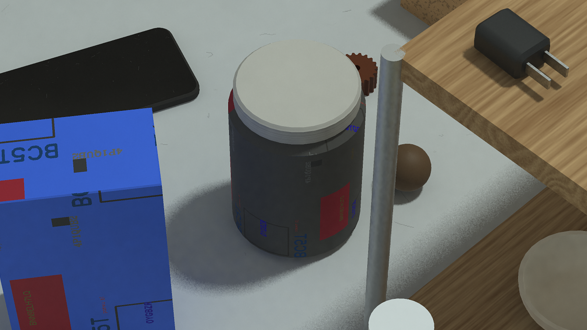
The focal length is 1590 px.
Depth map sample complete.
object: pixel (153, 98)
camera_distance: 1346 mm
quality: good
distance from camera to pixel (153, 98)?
1346 mm
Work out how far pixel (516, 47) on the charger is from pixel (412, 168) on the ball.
337 mm
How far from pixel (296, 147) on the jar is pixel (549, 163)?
281 mm
